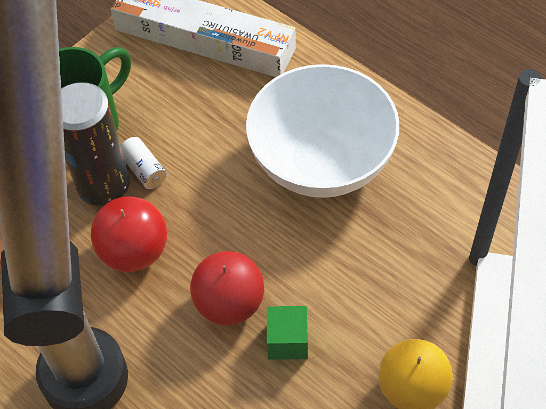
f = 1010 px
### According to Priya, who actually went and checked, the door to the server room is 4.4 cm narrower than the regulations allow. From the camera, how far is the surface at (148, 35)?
It's about 109.4 cm away.

